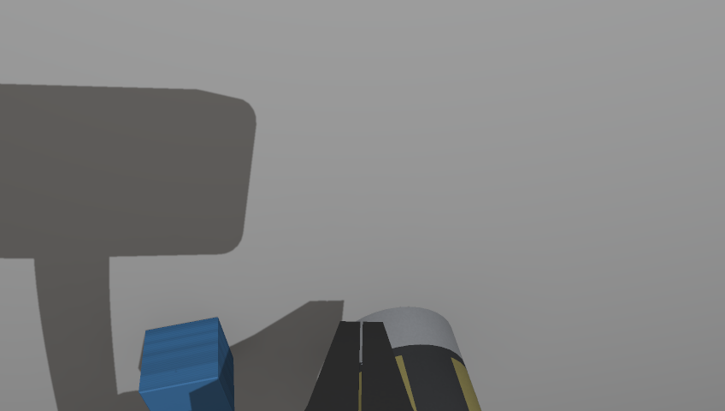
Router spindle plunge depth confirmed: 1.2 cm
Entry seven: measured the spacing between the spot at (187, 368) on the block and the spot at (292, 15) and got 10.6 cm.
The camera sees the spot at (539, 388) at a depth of 25.5 cm.
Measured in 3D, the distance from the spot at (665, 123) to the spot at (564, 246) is 5 cm.
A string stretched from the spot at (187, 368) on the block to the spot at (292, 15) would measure 10.6 cm.
